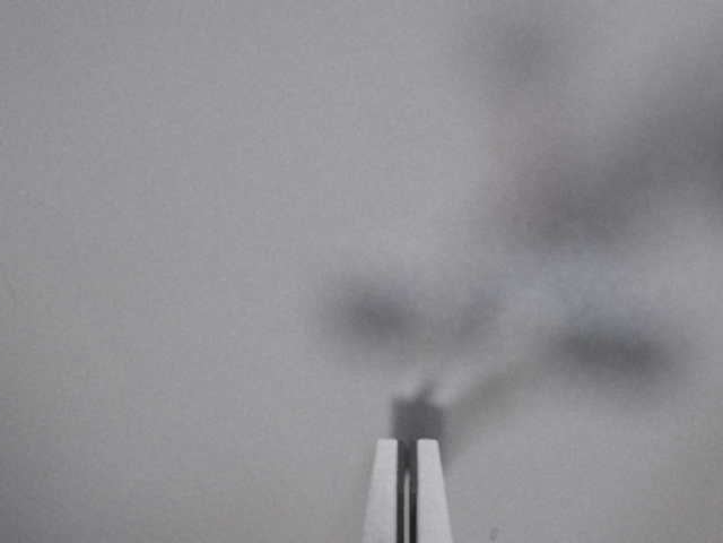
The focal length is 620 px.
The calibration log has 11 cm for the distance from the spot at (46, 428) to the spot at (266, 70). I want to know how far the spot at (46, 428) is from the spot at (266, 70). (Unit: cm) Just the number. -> 11
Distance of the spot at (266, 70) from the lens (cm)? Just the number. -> 12.1
